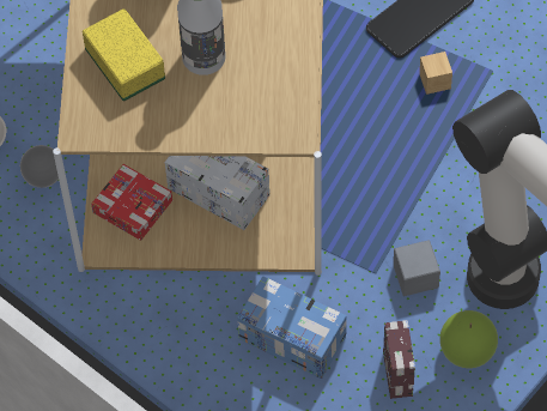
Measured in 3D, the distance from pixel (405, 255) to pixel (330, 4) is 0.45 metres.
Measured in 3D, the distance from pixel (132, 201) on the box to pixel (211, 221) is 0.11 metres.
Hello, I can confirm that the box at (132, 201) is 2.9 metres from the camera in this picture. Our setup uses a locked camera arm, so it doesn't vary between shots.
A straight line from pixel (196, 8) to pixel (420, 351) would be 0.57 metres long.
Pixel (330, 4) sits 3.09 metres from the camera.
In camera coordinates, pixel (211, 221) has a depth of 2.91 metres.
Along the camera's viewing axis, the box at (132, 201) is 2.9 metres out.
